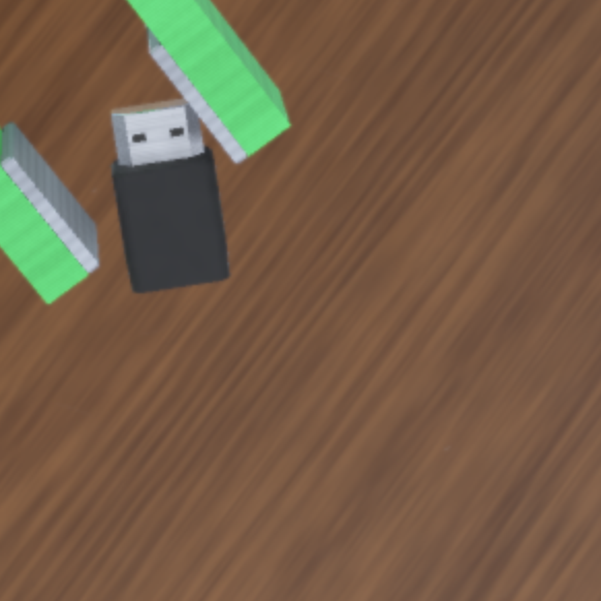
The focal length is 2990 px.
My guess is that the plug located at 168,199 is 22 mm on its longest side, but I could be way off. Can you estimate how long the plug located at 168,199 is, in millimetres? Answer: 30
